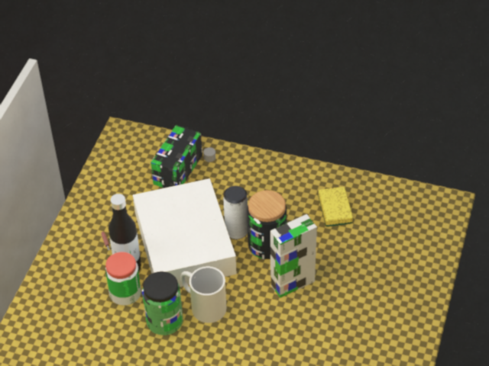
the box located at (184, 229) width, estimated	0.19 m.
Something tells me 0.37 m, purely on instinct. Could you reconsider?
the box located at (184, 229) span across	0.19 m.
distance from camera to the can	2.65 m.
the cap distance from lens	2.88 m.
